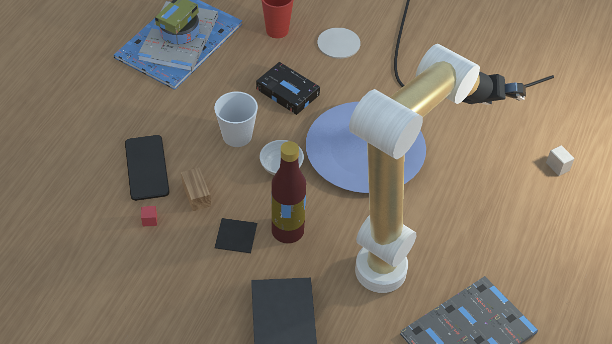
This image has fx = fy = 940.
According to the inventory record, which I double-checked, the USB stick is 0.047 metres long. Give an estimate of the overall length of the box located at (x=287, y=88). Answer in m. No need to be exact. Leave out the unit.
0.1
